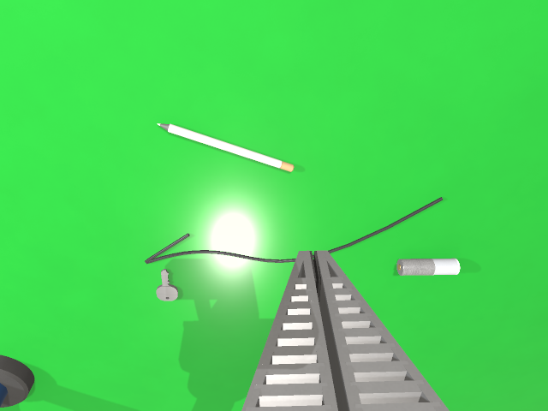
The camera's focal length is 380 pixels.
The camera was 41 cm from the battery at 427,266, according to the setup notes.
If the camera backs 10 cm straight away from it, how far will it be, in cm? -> 51 cm.
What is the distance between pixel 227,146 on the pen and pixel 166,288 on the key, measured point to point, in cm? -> Approximately 18.9 cm.
